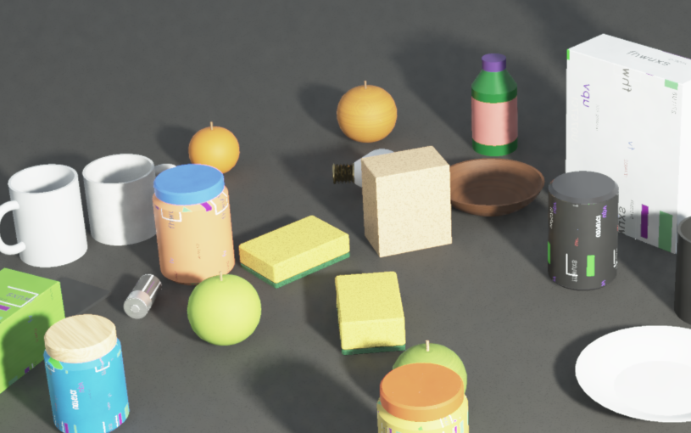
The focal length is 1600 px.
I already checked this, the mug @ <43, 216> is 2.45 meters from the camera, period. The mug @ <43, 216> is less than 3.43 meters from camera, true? yes
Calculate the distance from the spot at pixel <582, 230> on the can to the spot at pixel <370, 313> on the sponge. 0.33 meters
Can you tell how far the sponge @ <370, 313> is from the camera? 2.21 meters
